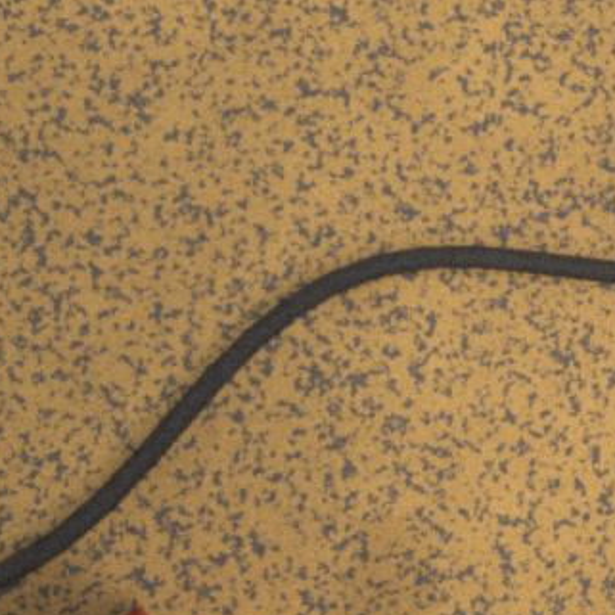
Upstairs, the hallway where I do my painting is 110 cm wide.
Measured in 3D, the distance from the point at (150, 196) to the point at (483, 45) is 7.5 cm.
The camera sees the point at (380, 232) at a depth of 18.3 cm.
